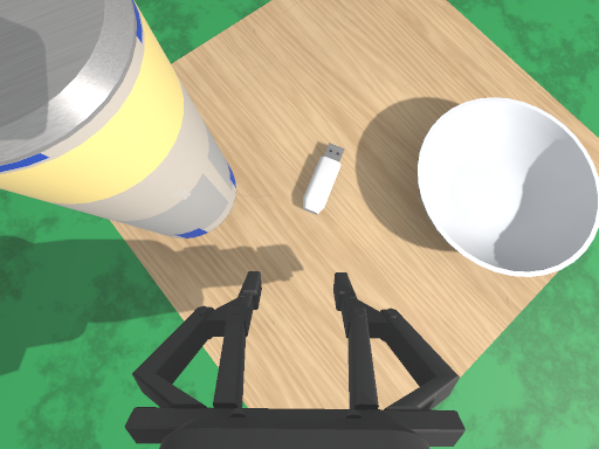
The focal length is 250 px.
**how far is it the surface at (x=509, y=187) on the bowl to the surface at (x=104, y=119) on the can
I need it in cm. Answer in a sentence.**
The distance is about 23.2 centimeters.

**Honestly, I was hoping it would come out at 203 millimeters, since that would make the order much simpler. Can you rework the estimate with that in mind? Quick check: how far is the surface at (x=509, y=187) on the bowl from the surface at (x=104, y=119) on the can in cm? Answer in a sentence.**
I get 23.2 centimeters.

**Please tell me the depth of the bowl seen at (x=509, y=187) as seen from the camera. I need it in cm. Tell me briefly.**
17.9 centimeters from the camera.

